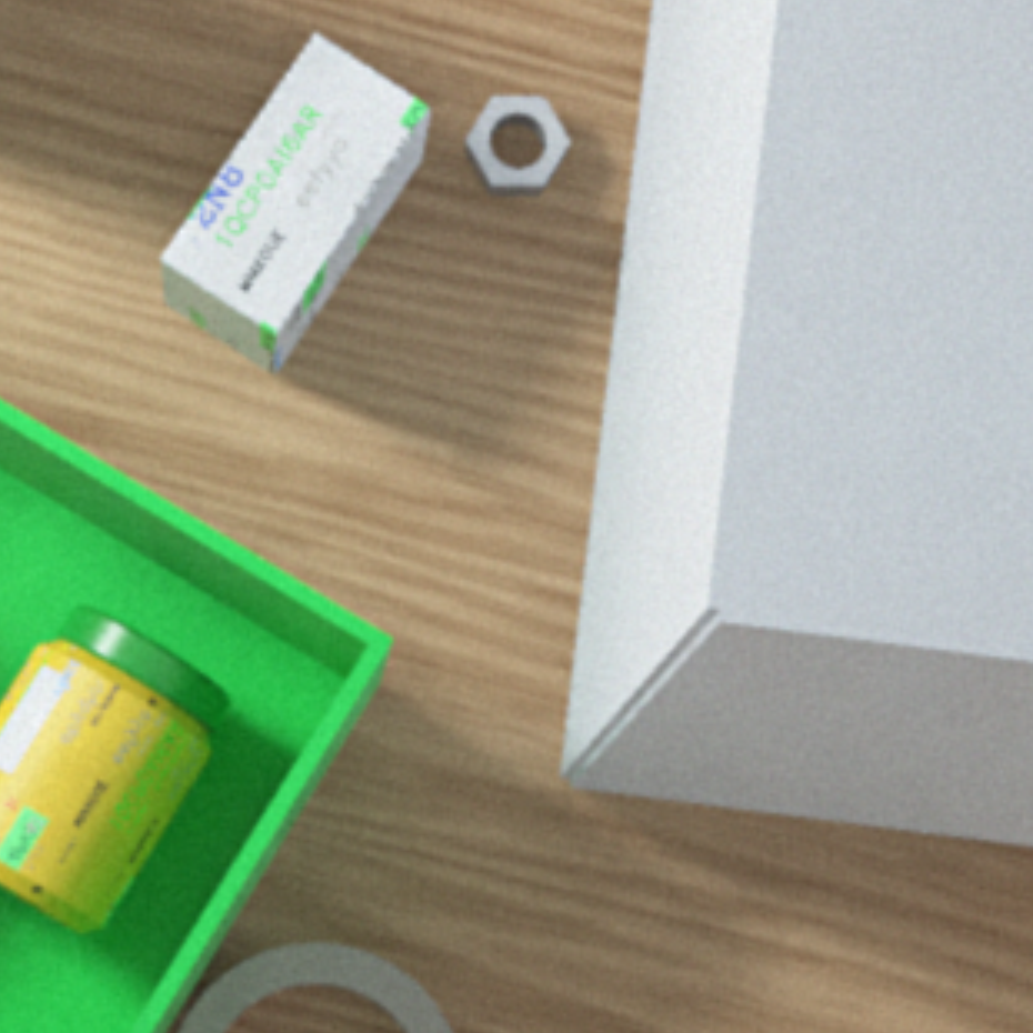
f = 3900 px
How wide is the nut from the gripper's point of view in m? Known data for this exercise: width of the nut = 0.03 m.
No need to estimate: it's 0.03 m.
